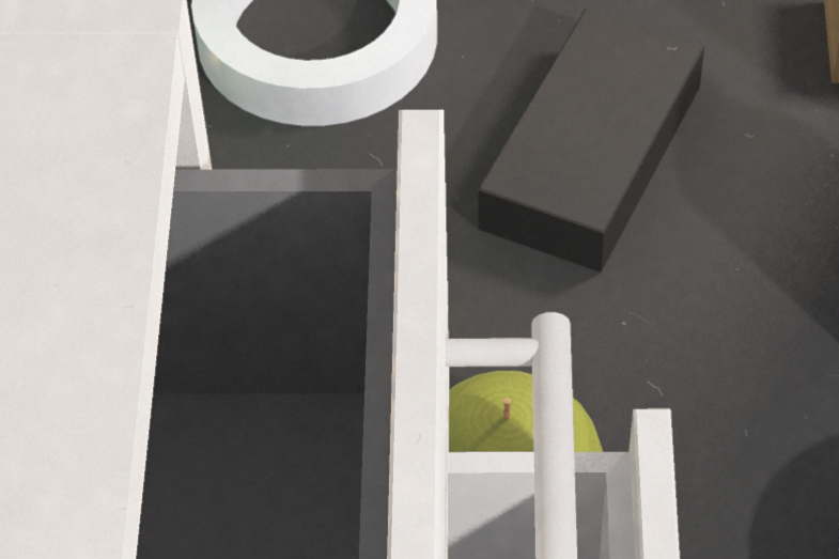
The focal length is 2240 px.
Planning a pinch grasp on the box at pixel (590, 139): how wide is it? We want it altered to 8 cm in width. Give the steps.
Depth ≈ 94.9 cm
Edge pixels: (529, 105), (654, 172)
Apparent size = √((654 - 529)² + (172 - 105)²) = 142 px
True size = depth × apparent size / focal length = 94.9 × 142 / 2240 = 6.0 cm
